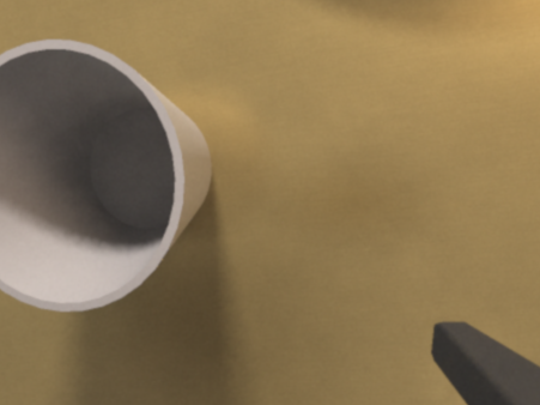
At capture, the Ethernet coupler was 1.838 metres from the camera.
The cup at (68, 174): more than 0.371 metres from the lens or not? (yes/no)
No.
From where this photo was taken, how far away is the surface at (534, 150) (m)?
0.234 metres.
